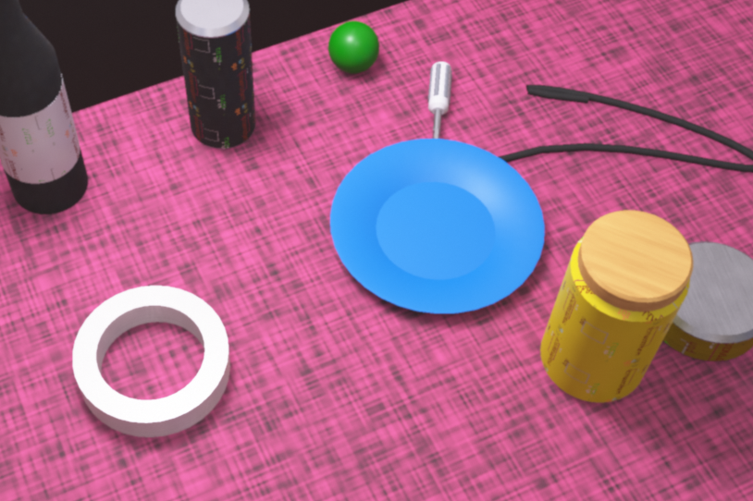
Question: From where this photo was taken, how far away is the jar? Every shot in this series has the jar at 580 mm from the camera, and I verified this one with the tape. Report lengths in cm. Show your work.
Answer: Depth ~ 58.0 cm (from the question)
Answer: 58.0 cm
